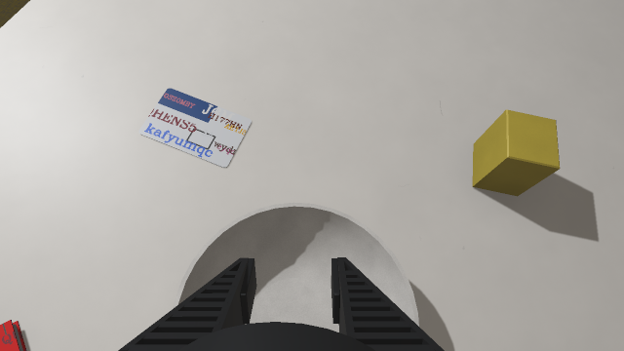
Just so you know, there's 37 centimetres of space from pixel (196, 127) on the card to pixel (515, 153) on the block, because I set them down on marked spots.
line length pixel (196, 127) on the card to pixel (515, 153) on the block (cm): 37
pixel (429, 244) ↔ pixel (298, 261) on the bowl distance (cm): 15
